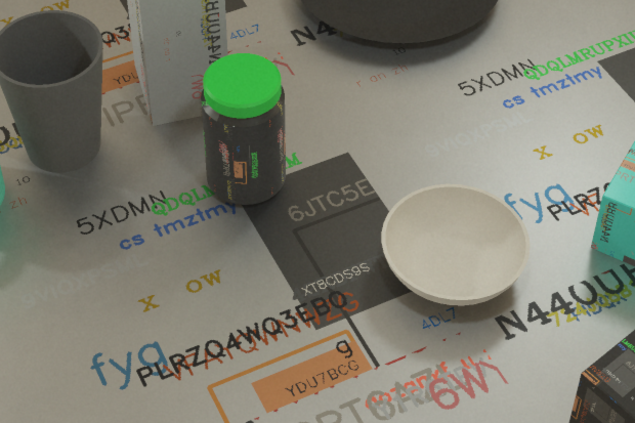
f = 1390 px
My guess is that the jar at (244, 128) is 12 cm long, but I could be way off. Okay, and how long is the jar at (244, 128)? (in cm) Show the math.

Distance ≈ 109.1 cm
Edges: (241, 53), (246, 204)
Apparent size = √((246 - 241)² + (204 - 53)²) = 151 px
Real size = distance · apparent size / focal length = 109.1 · 151 / 1390 = 11.9 cm
